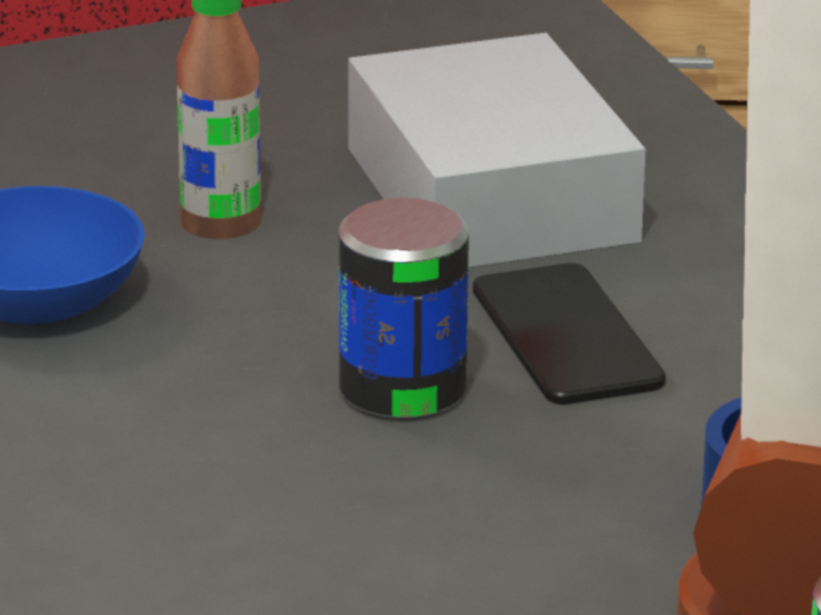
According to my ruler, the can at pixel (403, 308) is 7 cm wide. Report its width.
7 cm
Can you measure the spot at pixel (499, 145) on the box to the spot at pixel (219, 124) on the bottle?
17 cm
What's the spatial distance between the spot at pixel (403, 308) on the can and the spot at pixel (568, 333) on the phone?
15 cm
